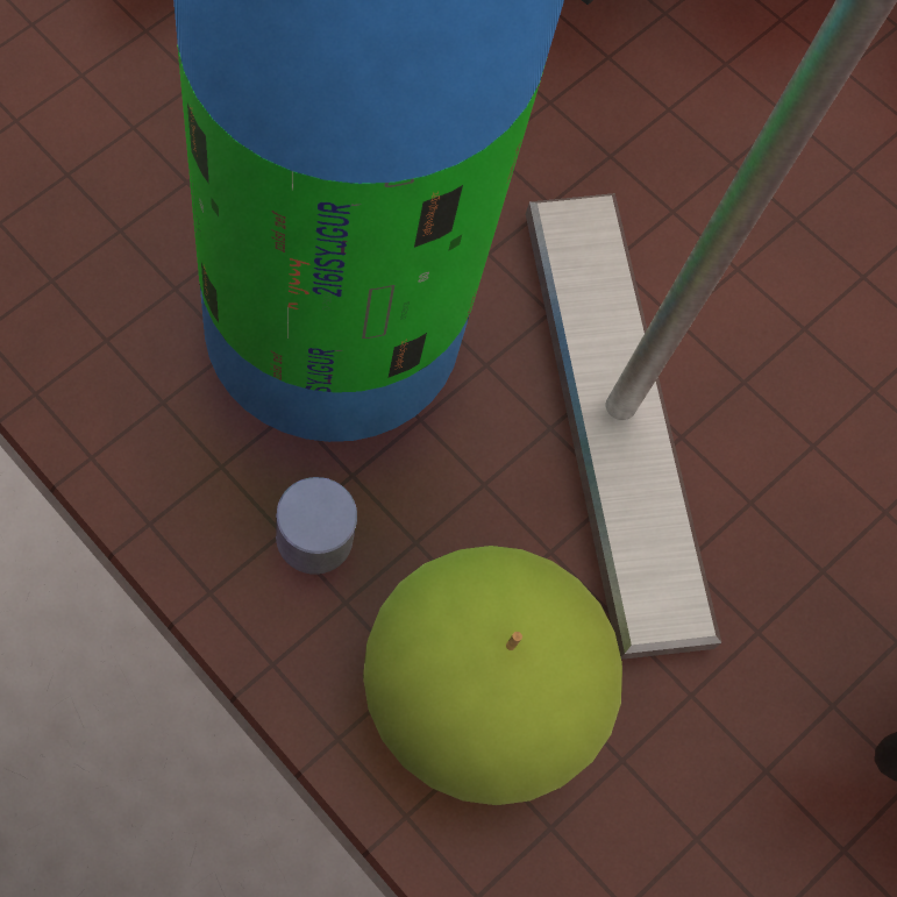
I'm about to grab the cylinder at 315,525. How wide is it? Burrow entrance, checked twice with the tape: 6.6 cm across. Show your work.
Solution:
Depth ≈ 41.9 cm
Edges: (277, 522), (355, 528)
Apparent span = √((355 − 277)² + (528 − 522)²) = 78 px
Focal length ≈ 1370 px
Real span = depth × apparent span / focal length = 41.9 × 78 / 1370 = 2.4 cm
